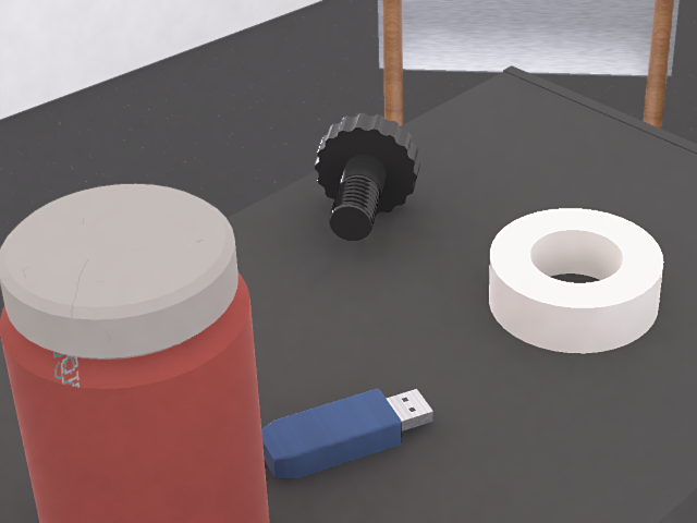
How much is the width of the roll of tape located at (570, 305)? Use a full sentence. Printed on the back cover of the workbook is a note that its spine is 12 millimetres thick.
Width-wise, the roll of tape located at (570, 305) comes in at 58 millimetres.
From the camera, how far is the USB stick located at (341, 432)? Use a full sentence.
The USB stick located at (341, 432) sits 453 millimetres from the camera.
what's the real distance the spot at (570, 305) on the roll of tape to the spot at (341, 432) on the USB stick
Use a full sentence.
In the real scene, the spot at (570, 305) on the roll of tape and the spot at (341, 432) on the USB stick are separated by 90 millimetres, point to point.
